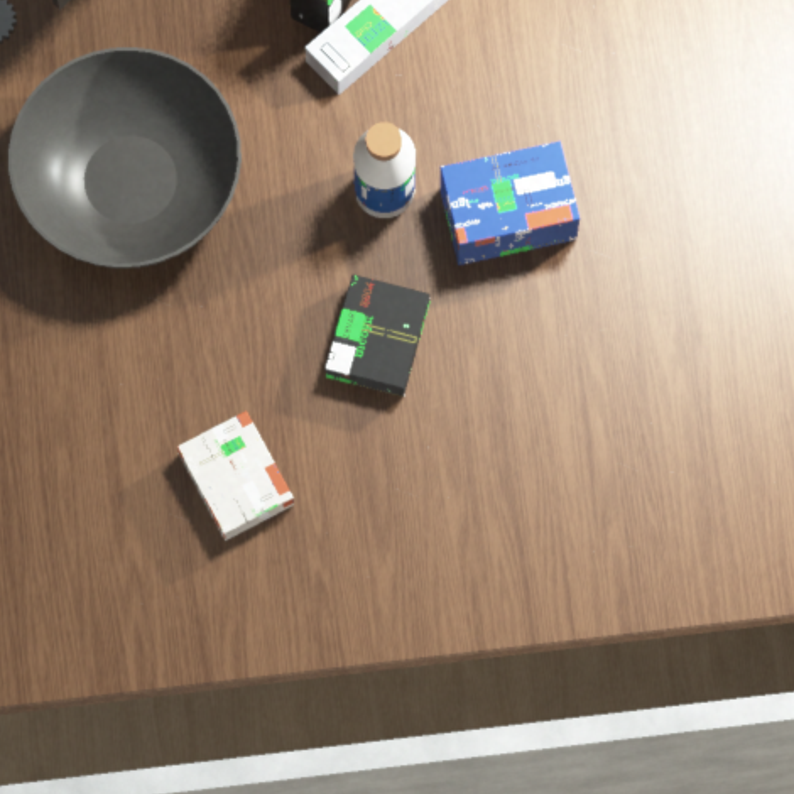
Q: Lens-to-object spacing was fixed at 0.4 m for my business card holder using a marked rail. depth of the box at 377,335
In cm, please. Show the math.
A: Actual span ≈ 6.8 cm
Opposite edges: (339, 324), (415, 346)
Span in the image = √((415 − 339)² + (346 − 324)²) = 79 px
Focal length ≈ 3630 px
Distance from the camera = focal length × actual span ÷ span in the image = 3630 × 6.8 ÷ 79 = 312.5 cm
